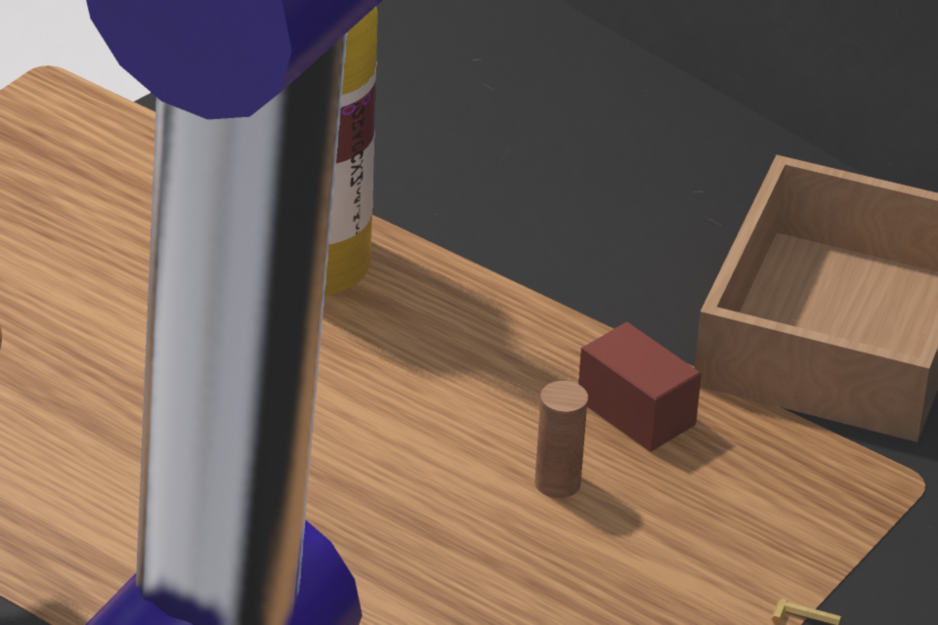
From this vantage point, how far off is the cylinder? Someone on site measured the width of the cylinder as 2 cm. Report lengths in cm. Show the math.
Physical span ≈ 2.0 cm, as given
Edges: (537, 437), (583, 441)
Span in pixels = √((583 - 537)² + (441 - 437)²) = 46 px
Focal length ≈ 3470 px
Distance = focal length × physical span / span in pixels = 3470 × 2.0 / 46 = 150.9 cm
